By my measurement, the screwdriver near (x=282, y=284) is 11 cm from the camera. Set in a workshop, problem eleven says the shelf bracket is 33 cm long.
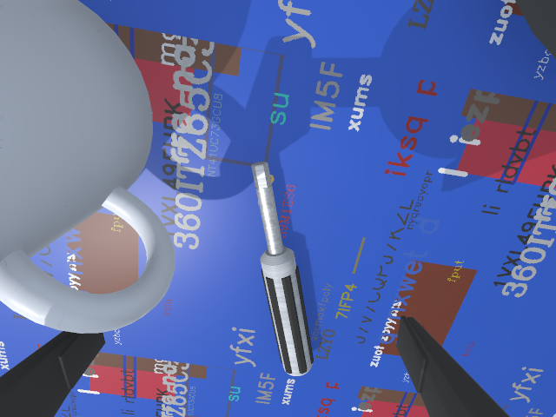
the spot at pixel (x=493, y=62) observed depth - 9 cm
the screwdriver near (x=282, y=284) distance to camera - 11 cm
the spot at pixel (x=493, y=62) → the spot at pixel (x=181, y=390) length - 18 cm
